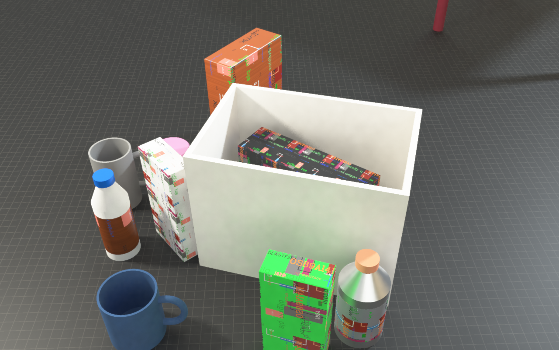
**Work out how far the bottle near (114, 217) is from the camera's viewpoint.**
818 mm

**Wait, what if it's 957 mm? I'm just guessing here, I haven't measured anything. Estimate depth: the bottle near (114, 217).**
818 mm

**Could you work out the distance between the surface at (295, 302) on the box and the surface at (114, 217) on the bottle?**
326 mm

